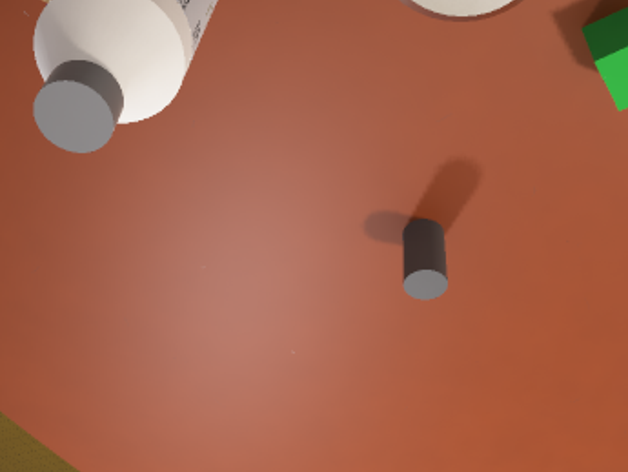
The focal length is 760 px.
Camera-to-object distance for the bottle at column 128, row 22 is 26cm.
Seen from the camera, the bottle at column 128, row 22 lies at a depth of 26cm.
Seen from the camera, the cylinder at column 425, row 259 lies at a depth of 42.6cm.
